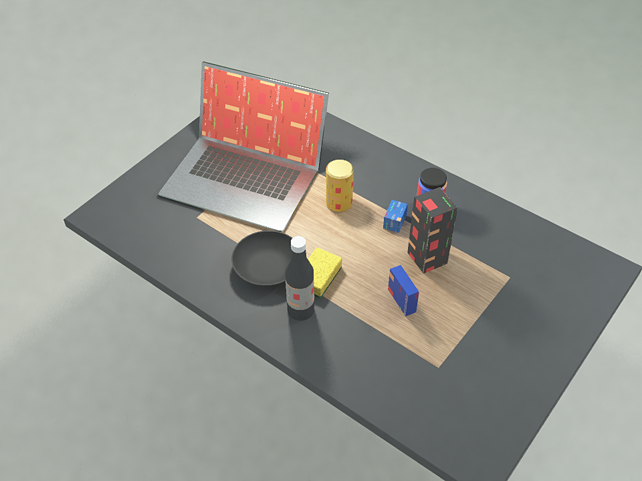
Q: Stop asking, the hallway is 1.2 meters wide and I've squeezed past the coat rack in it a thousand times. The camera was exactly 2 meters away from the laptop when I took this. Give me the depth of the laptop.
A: 2 meters
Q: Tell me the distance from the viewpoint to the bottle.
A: 1.6 meters
